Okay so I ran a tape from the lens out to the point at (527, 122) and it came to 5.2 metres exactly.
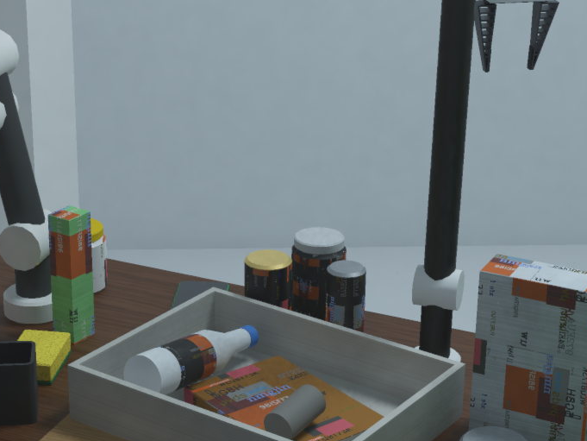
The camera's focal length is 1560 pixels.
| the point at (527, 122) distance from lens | 5.2 metres |
